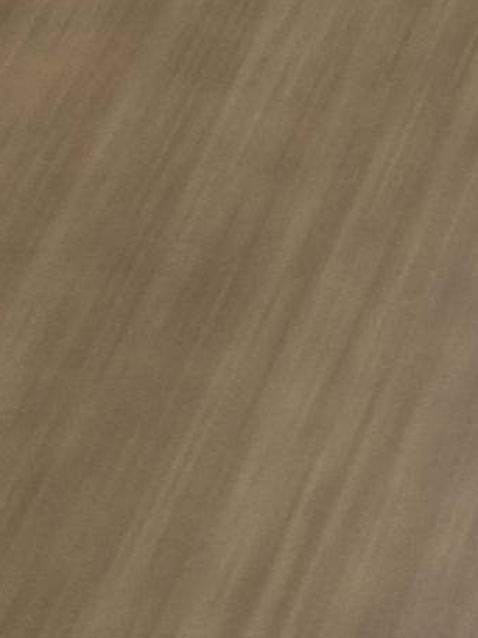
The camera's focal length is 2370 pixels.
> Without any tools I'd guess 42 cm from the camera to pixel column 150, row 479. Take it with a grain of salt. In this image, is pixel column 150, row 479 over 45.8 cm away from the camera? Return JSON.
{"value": true}
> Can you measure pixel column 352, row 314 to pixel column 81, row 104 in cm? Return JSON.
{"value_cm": 10.3}
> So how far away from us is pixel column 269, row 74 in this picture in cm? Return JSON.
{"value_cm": 65.7}
